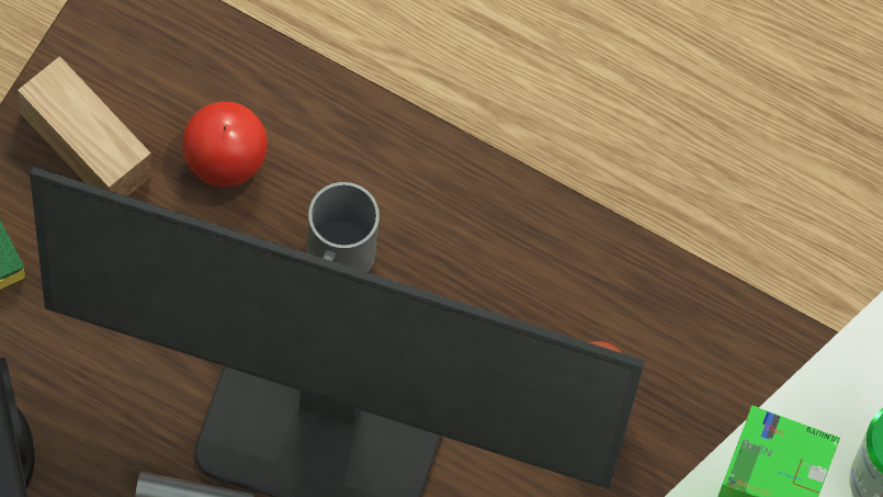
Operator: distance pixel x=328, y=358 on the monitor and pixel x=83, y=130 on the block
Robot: 0.4 m
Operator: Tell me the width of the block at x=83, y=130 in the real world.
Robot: 0.07 m
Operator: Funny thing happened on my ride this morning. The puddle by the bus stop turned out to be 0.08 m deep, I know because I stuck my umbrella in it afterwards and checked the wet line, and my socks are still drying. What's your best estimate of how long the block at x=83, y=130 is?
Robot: 0.15 m
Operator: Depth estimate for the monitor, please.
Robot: 4.03 m
